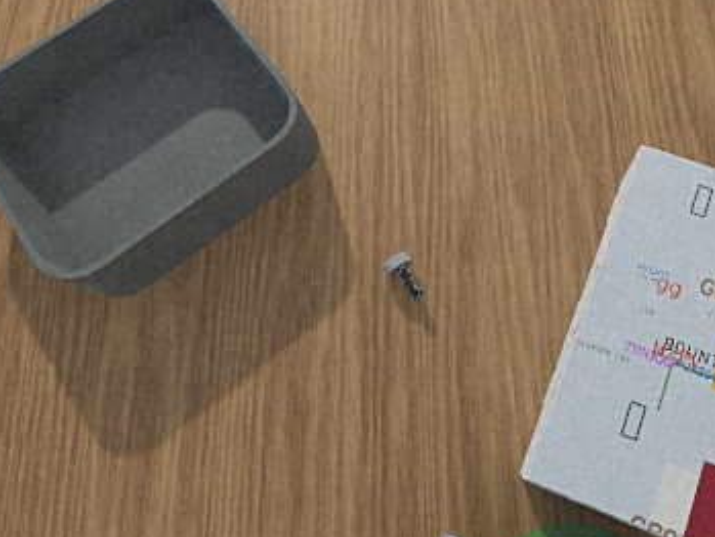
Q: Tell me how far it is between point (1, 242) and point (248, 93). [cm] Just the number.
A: 15.3
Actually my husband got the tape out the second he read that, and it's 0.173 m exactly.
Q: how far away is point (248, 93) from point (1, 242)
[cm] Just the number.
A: 17.3
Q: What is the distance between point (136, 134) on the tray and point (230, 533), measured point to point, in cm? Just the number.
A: 24.4
